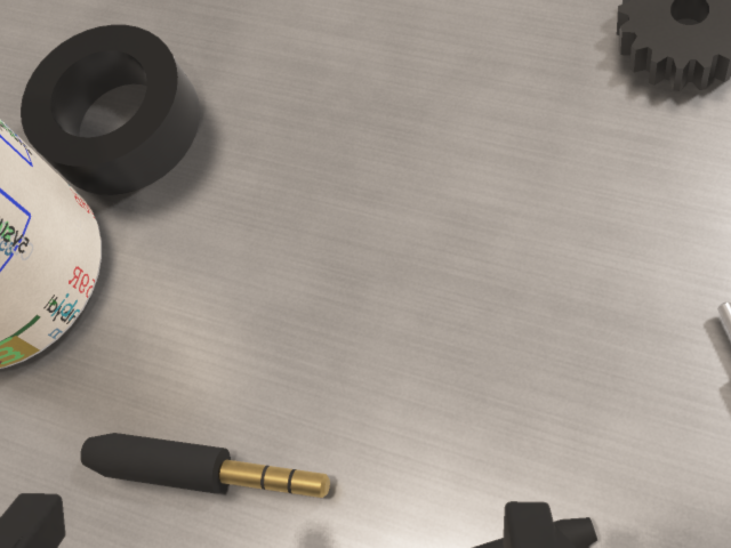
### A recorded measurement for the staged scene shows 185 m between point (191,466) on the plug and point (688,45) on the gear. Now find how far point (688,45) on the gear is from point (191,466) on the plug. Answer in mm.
Roughly 185 millimetres. The 185 m figure must have the wrong number or unit.

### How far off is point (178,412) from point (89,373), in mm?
That's roughly 32 millimetres.

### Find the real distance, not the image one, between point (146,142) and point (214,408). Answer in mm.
Roughly 84 millimetres.

